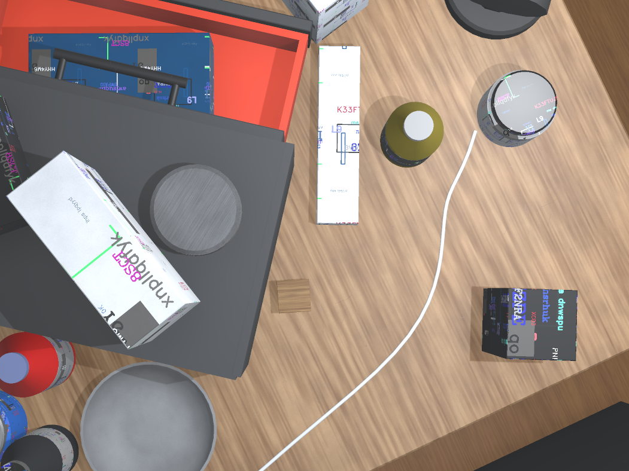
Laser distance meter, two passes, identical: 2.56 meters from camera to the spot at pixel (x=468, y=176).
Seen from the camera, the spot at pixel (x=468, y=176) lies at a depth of 2.56 meters.
